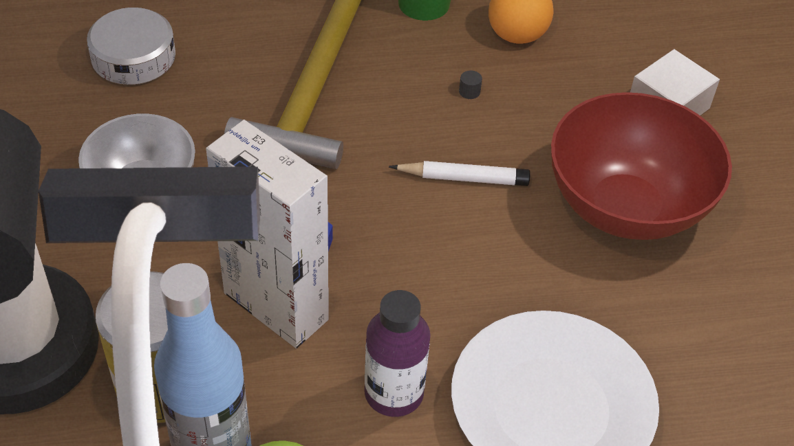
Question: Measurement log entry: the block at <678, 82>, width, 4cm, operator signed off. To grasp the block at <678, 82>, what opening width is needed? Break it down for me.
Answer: True size = 4.0 cm (given)
Answer: 4.0 cm
